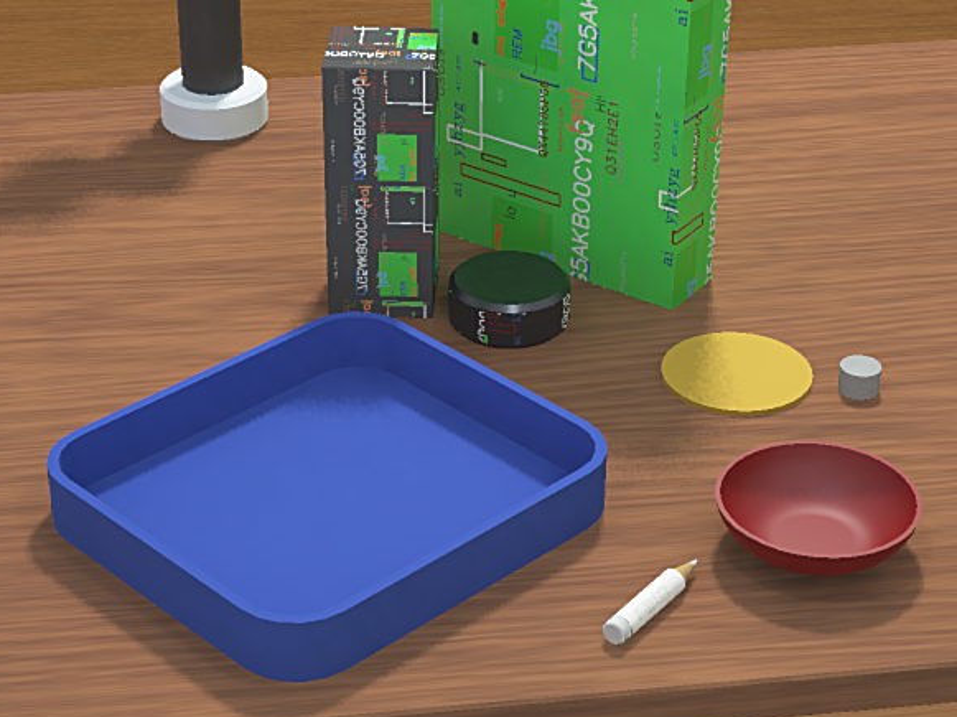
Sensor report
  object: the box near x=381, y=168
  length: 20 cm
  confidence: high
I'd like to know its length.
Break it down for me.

Real span: about 20.0 cm (as stated)
So the length is 20.0 cm.
